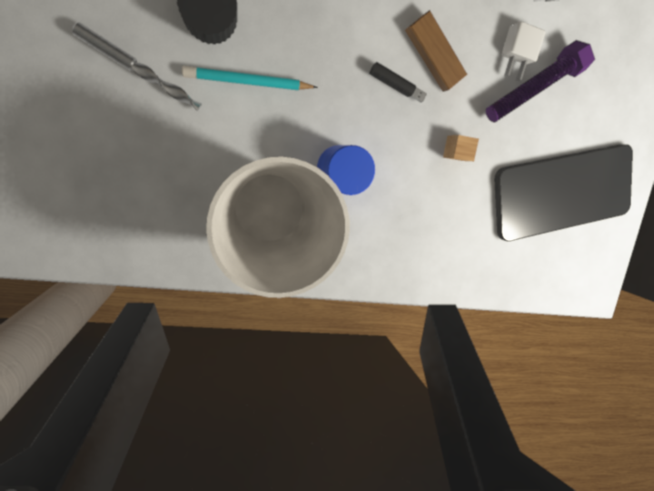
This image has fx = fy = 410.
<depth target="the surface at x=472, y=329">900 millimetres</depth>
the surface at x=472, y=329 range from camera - 900 millimetres
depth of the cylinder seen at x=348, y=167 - 240 millimetres
